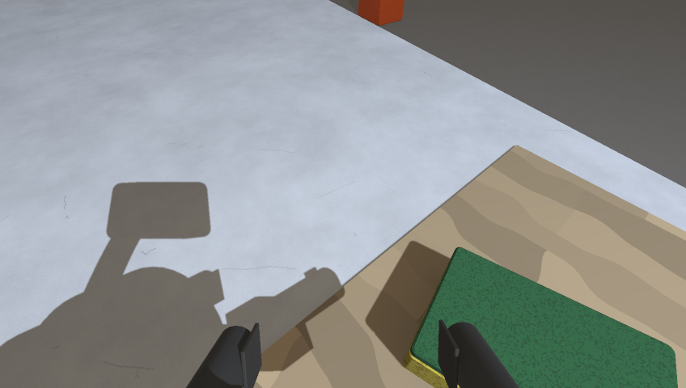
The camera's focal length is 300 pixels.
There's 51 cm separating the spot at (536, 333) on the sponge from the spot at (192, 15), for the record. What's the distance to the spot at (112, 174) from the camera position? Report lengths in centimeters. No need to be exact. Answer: 21 cm.
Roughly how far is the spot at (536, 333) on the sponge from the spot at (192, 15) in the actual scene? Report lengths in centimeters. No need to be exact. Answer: Straight line: 51 cm.
